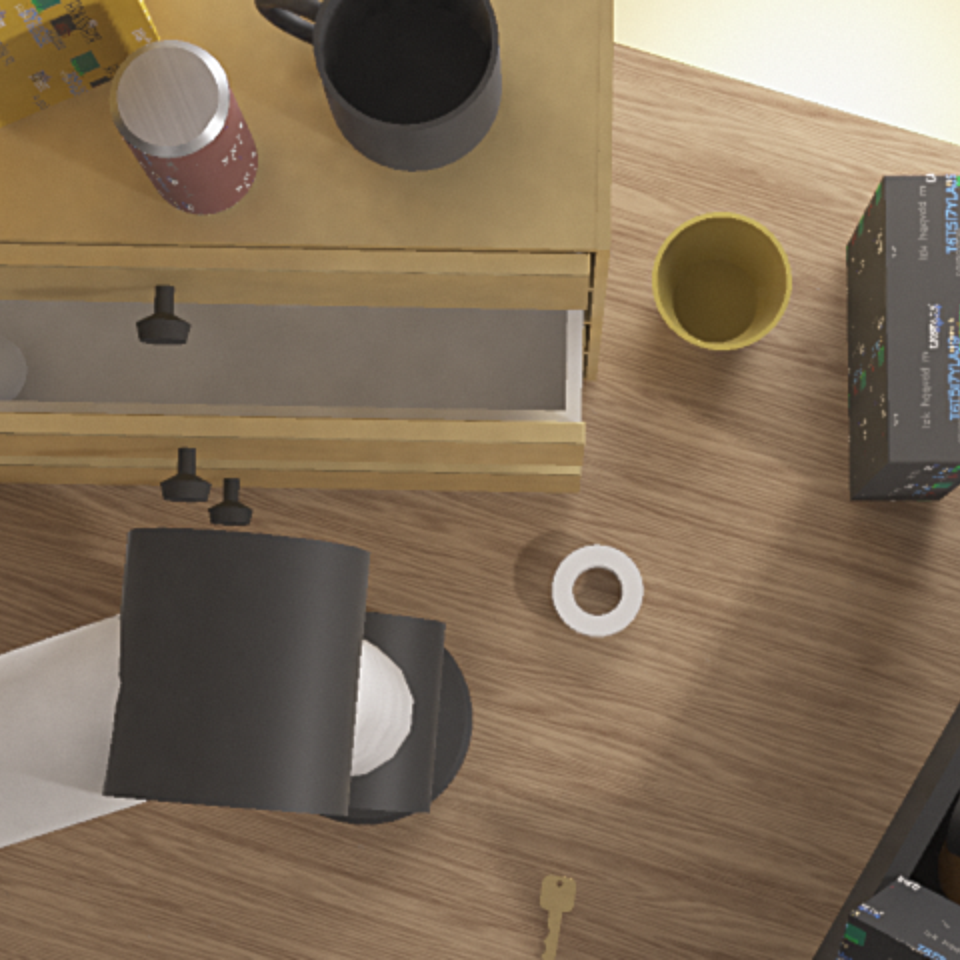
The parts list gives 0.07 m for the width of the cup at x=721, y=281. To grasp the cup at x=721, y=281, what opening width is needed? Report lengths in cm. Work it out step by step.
Actual span = 7.0 cm (from the question)
Answer: 7.0 cm
